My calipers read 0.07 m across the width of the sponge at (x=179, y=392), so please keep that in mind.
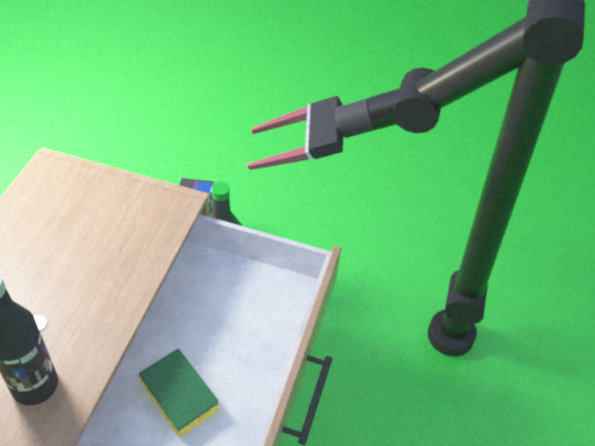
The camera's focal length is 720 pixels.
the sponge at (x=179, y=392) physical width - 0.07 m
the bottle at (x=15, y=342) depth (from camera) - 0.81 m
